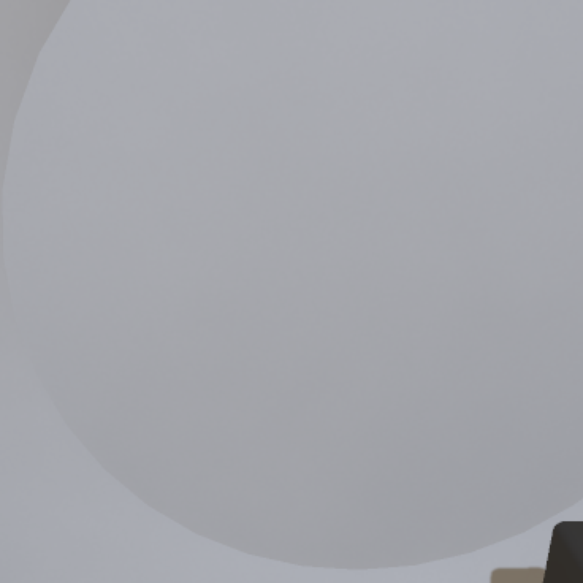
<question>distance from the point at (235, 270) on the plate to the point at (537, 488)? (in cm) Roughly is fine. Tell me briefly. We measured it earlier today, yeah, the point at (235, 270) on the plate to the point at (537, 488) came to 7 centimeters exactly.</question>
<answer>Straight line: 7 centimeters.</answer>
